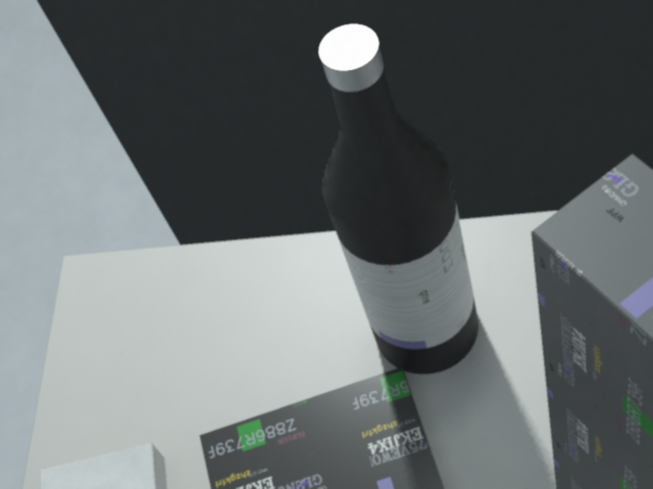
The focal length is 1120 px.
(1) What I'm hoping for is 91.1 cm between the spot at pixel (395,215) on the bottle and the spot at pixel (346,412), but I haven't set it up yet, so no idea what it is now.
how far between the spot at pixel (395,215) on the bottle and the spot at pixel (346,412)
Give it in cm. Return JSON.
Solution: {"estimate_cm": 19.9}
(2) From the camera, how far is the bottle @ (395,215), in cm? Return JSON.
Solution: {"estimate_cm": 63.3}
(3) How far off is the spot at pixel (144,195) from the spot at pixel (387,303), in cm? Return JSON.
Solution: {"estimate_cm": 136.9}
